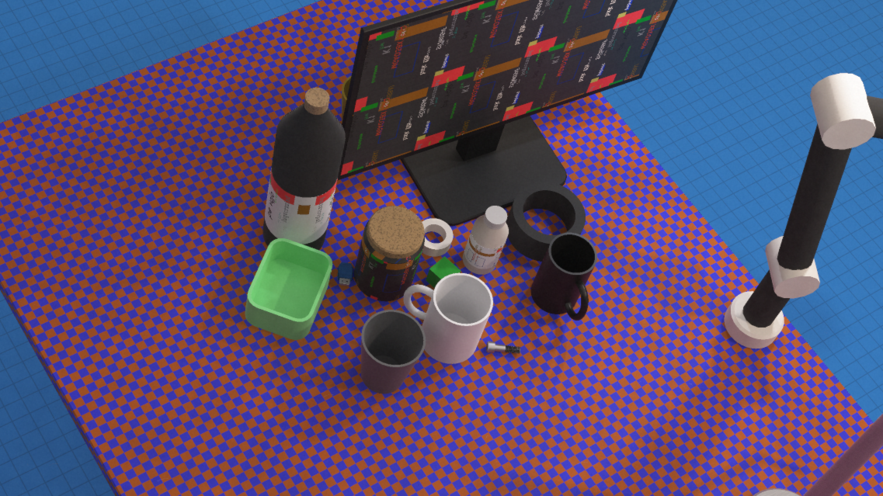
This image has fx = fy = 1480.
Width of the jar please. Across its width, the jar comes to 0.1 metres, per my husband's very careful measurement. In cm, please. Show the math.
Physical size = 10.0 cm (your figure)
Answer: 10.0 cm
